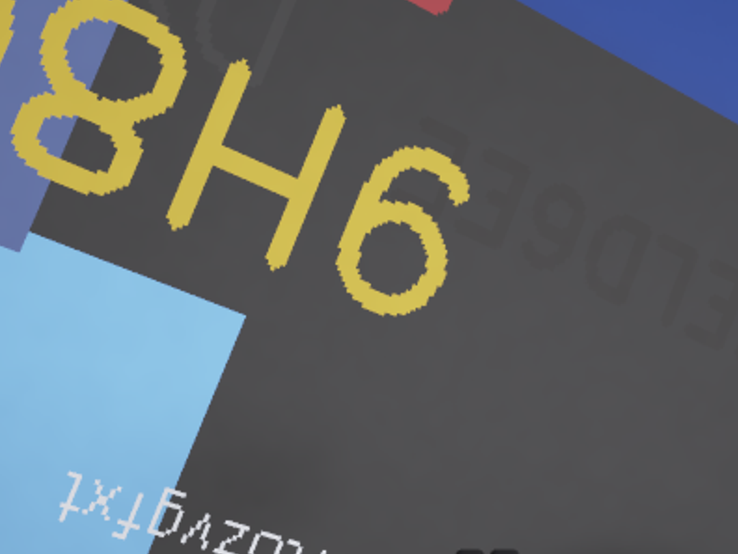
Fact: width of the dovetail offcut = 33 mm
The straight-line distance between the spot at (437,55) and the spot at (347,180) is 28 mm.
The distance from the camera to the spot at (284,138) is 158 mm.
